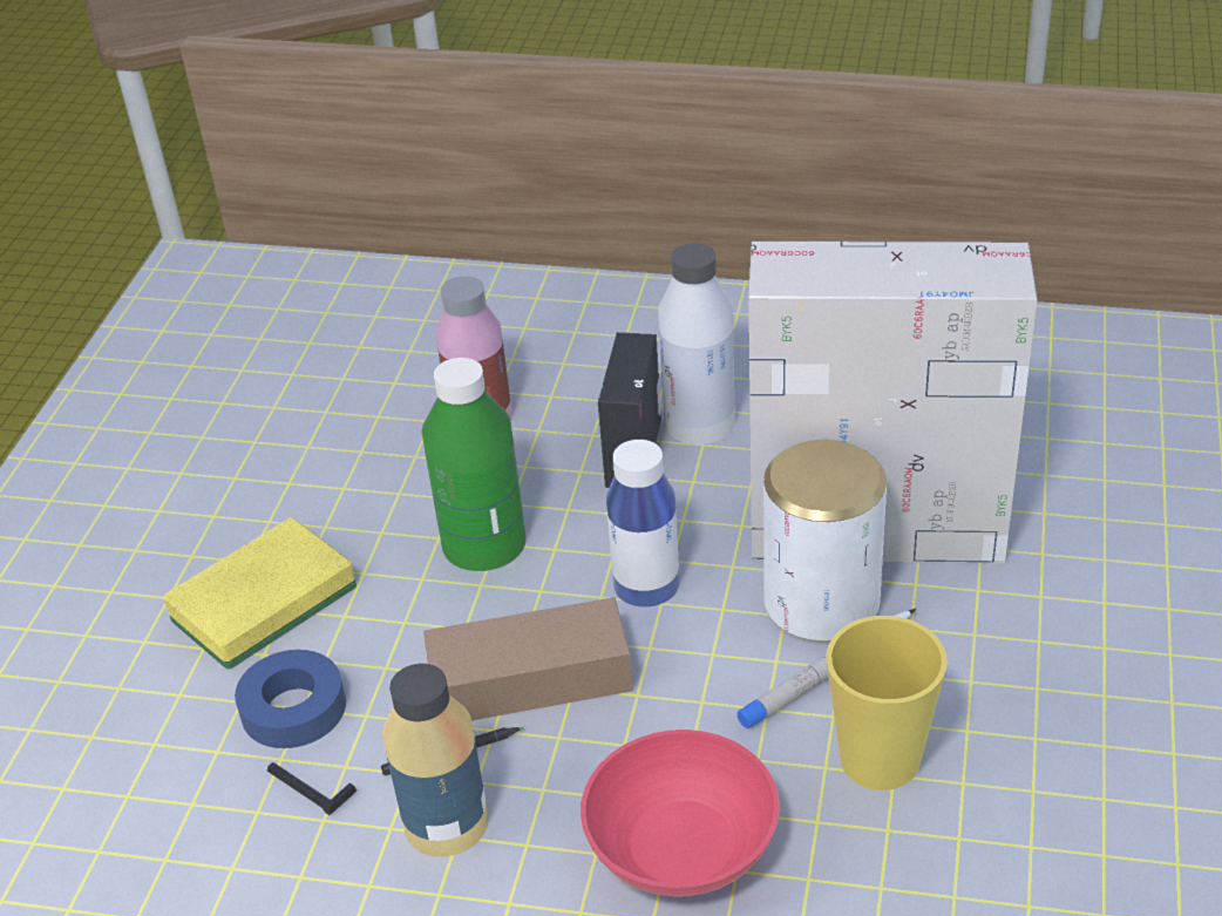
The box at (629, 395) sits 46 in from the camera.
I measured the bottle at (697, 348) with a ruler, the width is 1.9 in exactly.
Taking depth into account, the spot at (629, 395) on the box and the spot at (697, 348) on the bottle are 2.4 in apart.
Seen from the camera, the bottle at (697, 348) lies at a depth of 46.3 in.
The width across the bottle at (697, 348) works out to 1.9 in.
